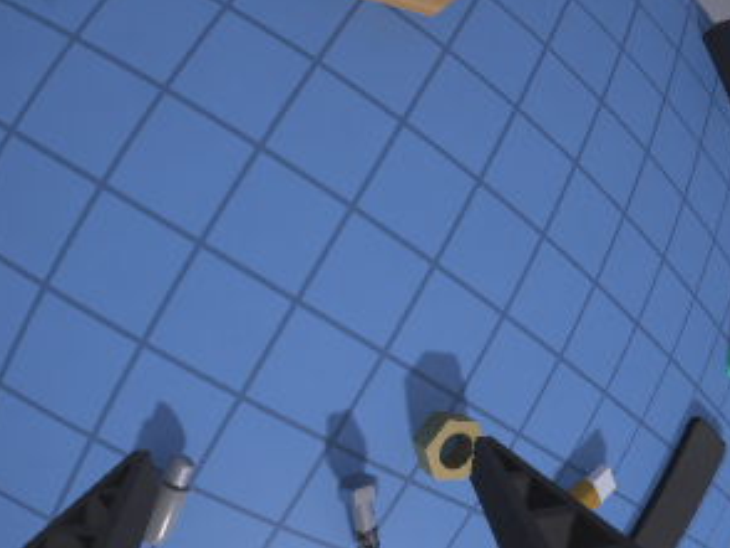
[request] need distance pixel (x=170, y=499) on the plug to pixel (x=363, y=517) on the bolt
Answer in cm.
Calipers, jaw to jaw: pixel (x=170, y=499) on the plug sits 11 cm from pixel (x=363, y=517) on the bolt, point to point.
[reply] Straight line: 11 centimeters.
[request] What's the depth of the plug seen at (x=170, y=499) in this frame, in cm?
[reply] That's 24 centimeters.
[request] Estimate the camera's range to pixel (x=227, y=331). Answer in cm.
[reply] The depth is 26.5 centimeters.
